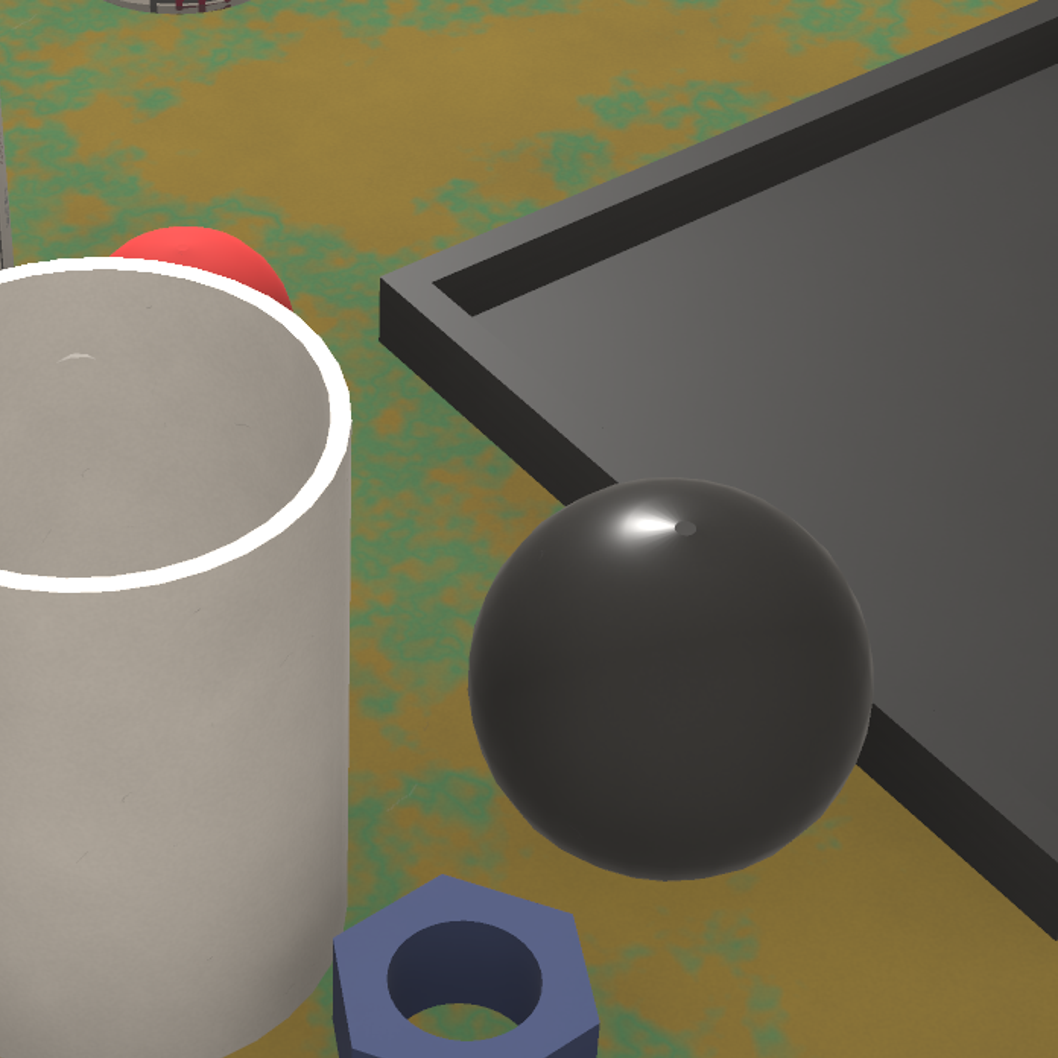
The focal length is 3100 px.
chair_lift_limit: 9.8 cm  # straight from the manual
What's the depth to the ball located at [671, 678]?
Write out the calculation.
Real size ~ 6.5 cm
Edge pixels: (468, 679), (873, 679)
Size in pixels = 873 - 468 = 405 px
Depth = focal length * real size / size in pixels = 3100 * 6.5 / 405 = 49.8 cm
